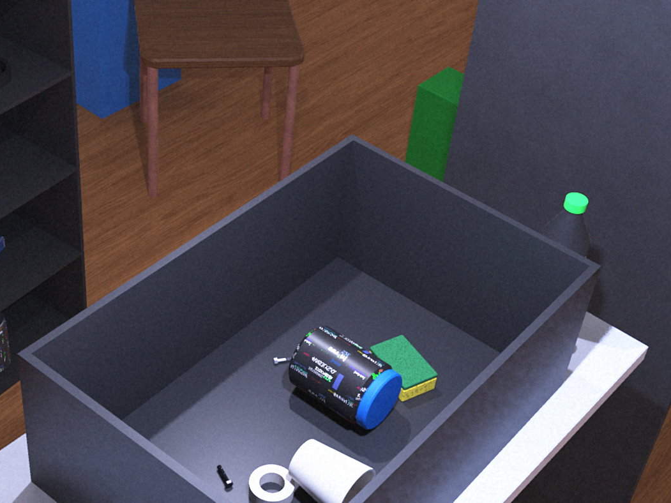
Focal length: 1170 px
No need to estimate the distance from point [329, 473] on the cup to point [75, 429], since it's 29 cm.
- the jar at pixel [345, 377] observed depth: 142 cm
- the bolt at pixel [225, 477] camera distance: 137 cm
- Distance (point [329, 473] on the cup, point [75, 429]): 29 cm
